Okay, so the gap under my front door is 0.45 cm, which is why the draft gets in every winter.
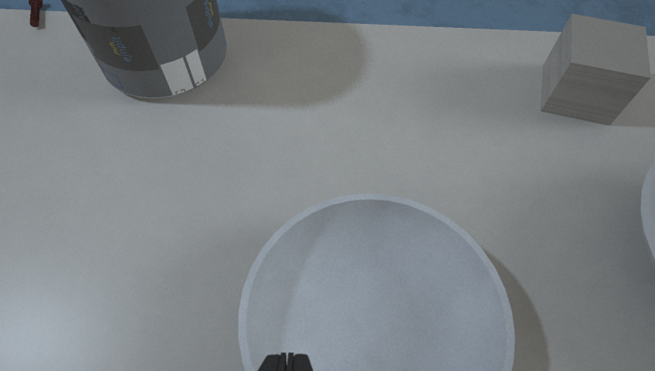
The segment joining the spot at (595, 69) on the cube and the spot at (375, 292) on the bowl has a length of 15.4 cm.
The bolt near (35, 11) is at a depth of 28.9 cm.
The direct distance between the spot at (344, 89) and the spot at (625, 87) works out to 14.4 cm.
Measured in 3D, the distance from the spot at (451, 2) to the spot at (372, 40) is 6.6 cm.
